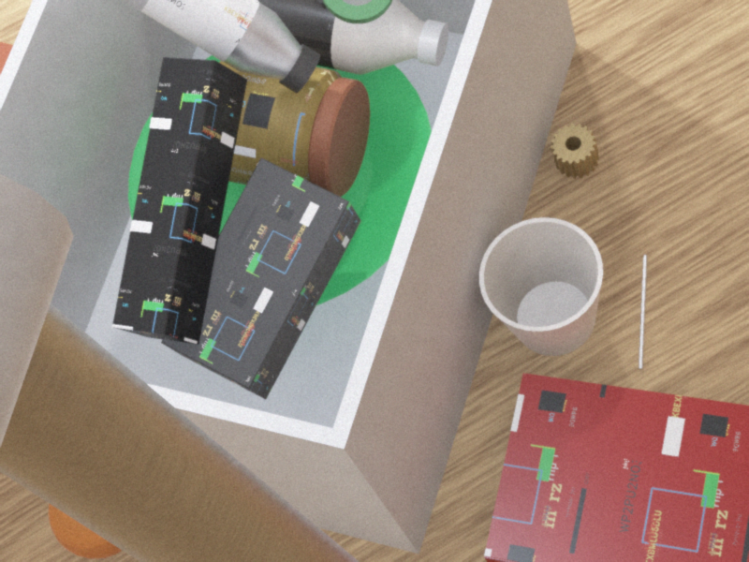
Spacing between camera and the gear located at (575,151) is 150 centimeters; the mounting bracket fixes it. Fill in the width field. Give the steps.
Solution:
Distance ≈ 150.0 cm (given)
Edge pixels: (553, 157), (596, 146)
Apparent span = sqrt((596 - 553)^2 + (157 - 146)^2) = 44 px
Focal length ≈ 1790 px
Real span = distance * apparent span / focal length = 150.0 * 44 / 1790 = 3.7 cm
